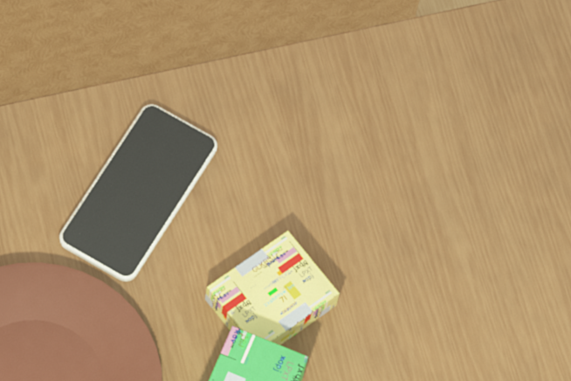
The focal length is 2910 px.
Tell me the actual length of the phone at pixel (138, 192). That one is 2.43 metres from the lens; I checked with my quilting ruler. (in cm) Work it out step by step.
Depth: about 243.0 cm (given)
Edge pixels: (92, 263), (184, 120)
Apparent size = sqrt((184 - 92)^2 + (263 - 120)^2) = 170 px
Physical size = depth * apparent size / focal length = 243.0 * 170 / 2910 = 14.2 cm
